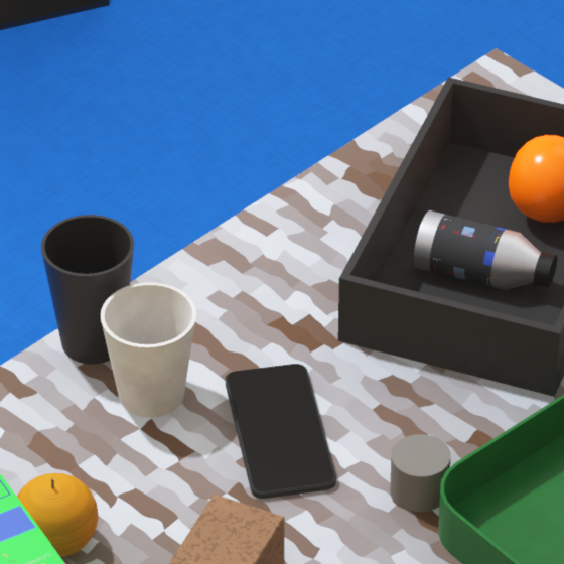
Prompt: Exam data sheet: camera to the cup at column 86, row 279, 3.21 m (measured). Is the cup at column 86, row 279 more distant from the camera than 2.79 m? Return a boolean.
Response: True

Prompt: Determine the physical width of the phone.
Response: 0.09 m

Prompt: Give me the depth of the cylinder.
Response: 3.13 m

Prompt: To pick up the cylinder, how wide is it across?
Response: 0.06 m

